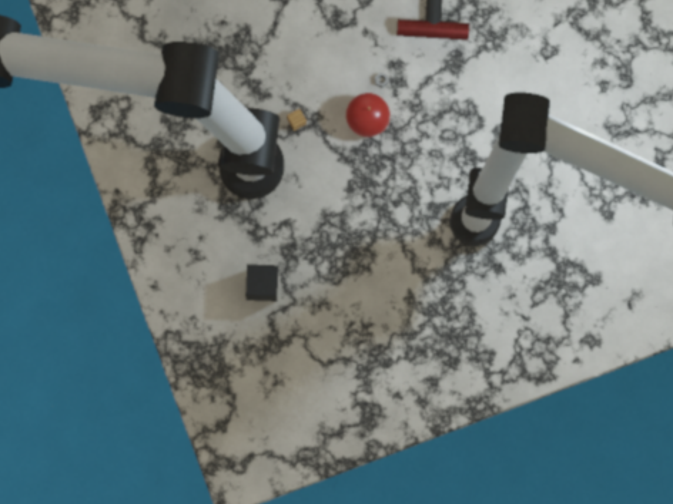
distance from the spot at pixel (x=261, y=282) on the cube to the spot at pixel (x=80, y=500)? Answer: 2.6 feet
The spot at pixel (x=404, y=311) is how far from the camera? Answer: 10.1 feet from the camera.
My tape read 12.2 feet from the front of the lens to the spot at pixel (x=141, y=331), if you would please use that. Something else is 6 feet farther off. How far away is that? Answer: That comes to 18.2 feet.
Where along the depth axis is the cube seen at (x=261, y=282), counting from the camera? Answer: The camera is 10 feet from the cube seen at (x=261, y=282).
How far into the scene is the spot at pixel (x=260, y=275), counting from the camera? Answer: 10 feet from the camera.
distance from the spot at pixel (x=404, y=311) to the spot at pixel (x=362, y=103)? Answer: Straight line: 1 foot.
